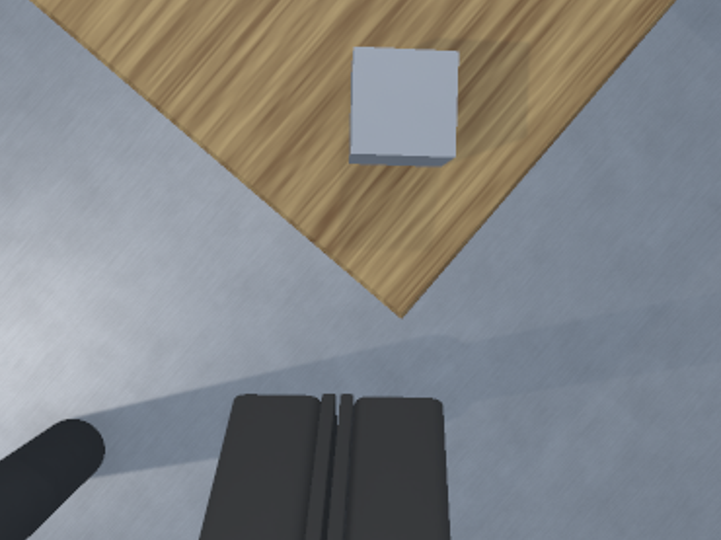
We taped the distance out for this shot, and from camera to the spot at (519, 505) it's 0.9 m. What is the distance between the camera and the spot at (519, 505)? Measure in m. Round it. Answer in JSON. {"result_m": 0.9}
